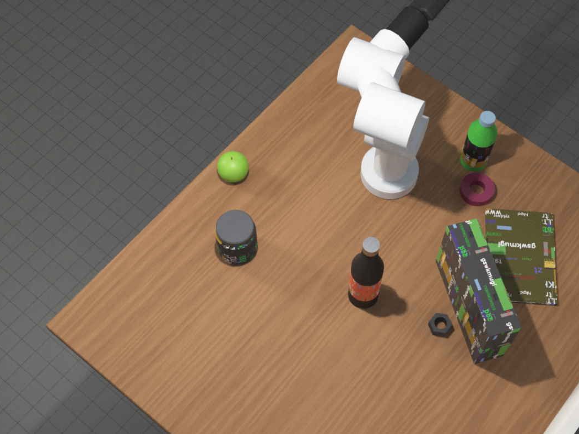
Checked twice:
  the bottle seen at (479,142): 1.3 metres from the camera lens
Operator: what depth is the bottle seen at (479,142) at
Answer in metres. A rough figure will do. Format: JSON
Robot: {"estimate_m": 1.3}
